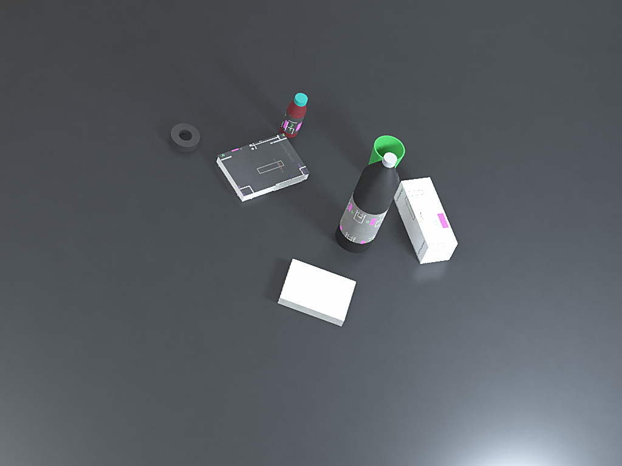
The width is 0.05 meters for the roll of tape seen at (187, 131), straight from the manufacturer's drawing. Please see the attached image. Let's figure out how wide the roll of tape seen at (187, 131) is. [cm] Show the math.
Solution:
Real span = 5.0 cm (your figure)
There's nothing to calculate: the width is 5.0 cm.
